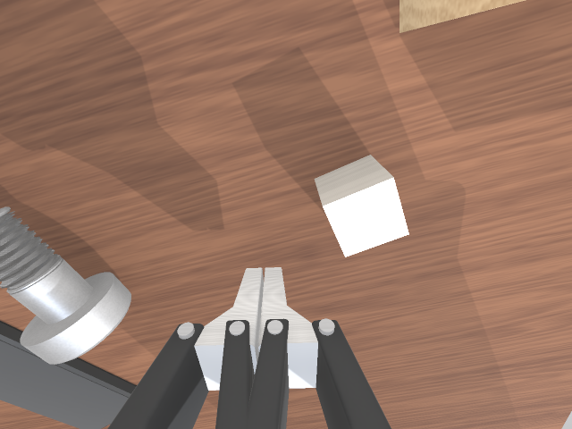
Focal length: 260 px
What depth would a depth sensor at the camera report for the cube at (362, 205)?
86 millimeters
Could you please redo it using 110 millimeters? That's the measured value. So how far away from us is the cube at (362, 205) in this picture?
110 millimeters
